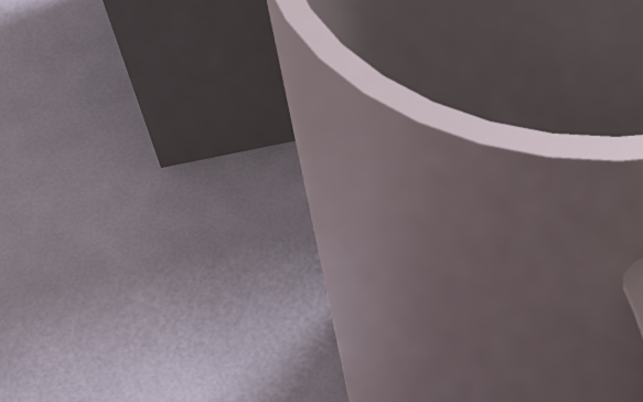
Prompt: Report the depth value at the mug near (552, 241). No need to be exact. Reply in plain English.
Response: The range from the camera to the mug near (552, 241) is 14cm.

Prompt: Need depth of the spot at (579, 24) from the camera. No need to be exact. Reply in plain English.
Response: The camera is separated from the spot at (579, 24) by 22cm.

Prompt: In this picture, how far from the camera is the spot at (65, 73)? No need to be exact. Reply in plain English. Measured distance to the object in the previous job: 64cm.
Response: The z-distance from the camera to the spot at (65, 73) is 30cm.

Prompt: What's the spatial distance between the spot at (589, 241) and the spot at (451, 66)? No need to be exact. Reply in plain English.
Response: Taking depth into account, the spot at (589, 241) and the spot at (451, 66) are 9cm apart.

